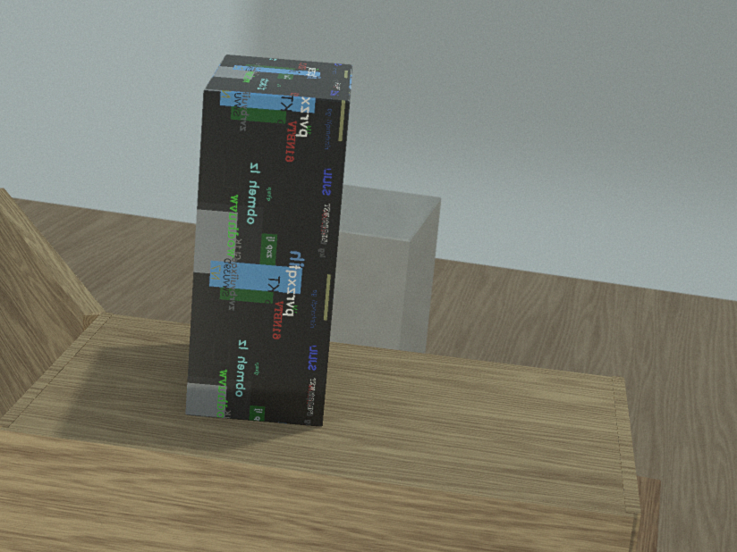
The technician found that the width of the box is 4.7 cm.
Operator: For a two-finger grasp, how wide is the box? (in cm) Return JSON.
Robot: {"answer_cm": 4.7}
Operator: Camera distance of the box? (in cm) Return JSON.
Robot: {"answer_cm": 48.7}
